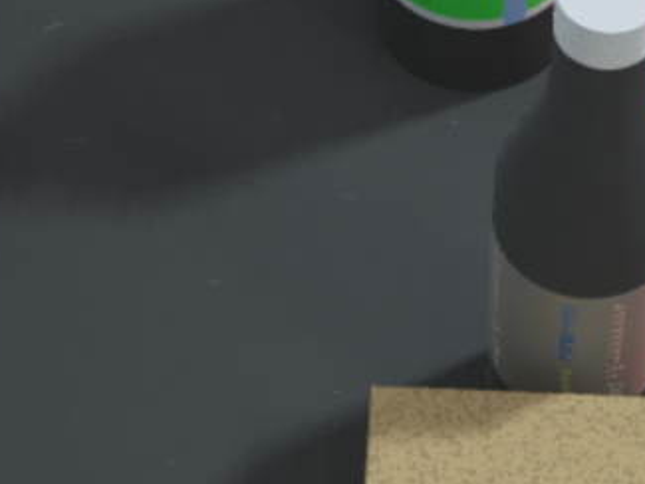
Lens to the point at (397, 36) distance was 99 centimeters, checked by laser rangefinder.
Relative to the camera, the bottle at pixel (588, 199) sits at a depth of 77.6 centimeters.
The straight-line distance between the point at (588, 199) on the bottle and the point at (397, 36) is 22.9 centimeters.
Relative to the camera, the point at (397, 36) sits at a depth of 99 centimeters.
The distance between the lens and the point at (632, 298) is 81.5 centimeters.
